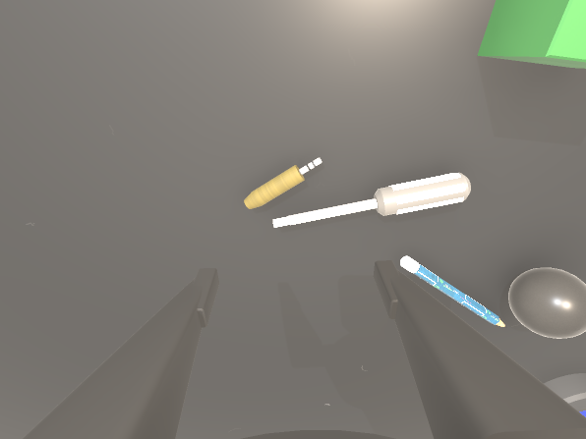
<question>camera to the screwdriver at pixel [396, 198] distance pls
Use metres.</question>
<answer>roughly 0.176 m</answer>
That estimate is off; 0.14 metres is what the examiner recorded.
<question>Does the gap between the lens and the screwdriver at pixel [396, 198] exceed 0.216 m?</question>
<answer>nope</answer>
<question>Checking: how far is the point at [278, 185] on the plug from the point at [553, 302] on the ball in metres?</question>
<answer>roughly 0.146 m</answer>
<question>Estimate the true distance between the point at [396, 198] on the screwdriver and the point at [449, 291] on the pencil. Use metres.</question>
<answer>roughly 0.076 m</answer>
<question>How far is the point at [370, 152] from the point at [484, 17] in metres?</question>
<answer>roughly 0.066 m</answer>
